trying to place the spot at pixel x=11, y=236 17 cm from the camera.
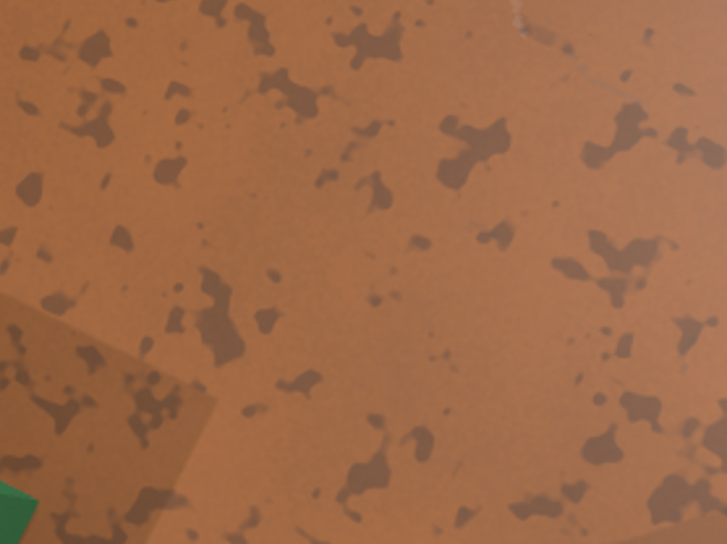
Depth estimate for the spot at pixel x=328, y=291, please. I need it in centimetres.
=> roughly 14.9 centimetres
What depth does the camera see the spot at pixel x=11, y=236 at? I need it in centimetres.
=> roughly 15.6 centimetres
